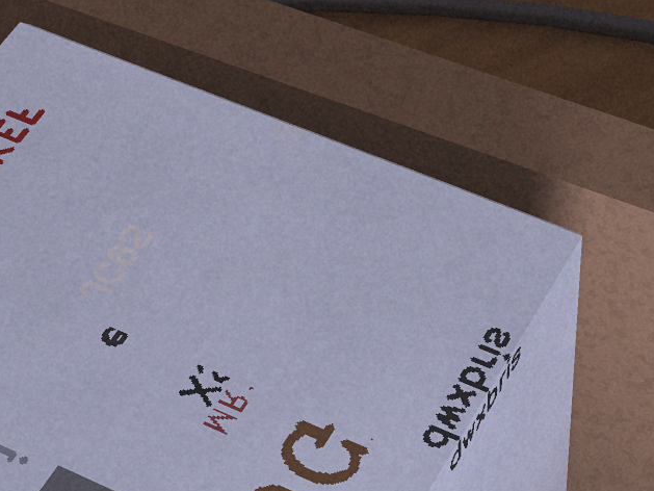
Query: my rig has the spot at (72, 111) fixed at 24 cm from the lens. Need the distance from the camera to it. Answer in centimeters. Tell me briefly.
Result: 24 cm, as you mentioned.
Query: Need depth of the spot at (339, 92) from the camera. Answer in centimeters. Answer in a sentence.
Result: The camera is 26.6 cm from the spot at (339, 92).
